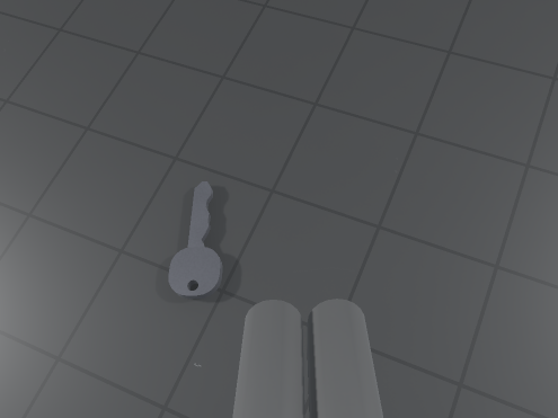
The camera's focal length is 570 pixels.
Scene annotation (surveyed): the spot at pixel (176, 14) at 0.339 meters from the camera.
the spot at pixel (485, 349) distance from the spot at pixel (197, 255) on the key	0.132 meters
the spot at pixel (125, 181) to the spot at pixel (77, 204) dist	0.026 meters
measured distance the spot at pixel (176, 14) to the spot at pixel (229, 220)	0.141 meters
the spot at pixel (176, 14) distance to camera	0.339 meters
